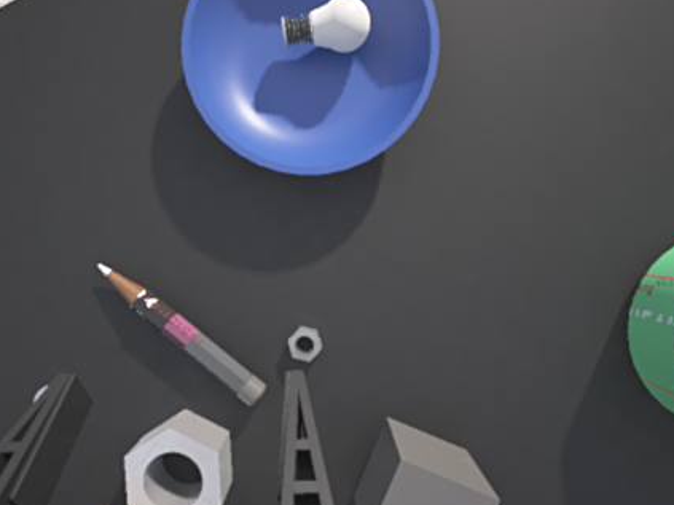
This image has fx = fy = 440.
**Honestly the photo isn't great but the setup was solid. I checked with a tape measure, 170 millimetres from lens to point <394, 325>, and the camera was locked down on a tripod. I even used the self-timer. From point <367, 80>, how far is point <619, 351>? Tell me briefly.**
Straight line: 140 millimetres.

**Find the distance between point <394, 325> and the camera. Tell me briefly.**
170 millimetres.

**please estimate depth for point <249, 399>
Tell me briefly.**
160 millimetres.

